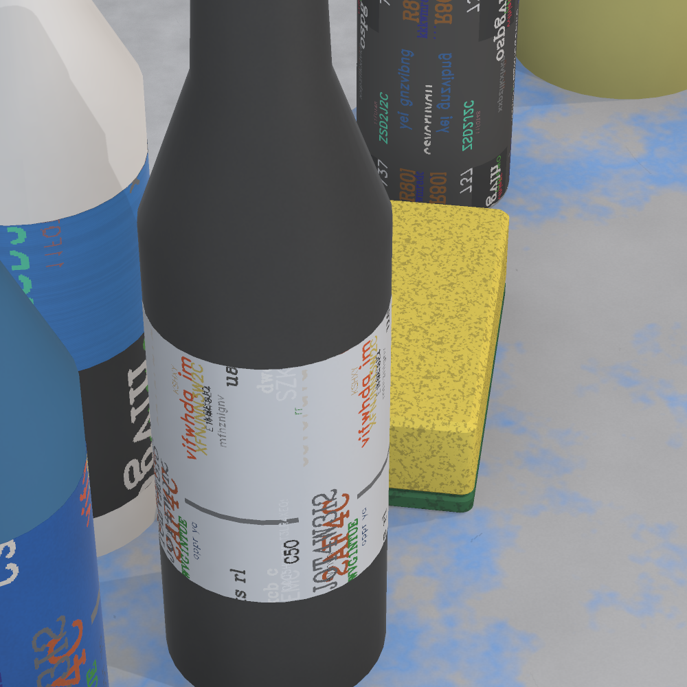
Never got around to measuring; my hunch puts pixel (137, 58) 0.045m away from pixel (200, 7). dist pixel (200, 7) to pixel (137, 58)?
roughly 1.817m
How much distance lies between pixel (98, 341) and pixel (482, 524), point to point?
roughly 0.129m
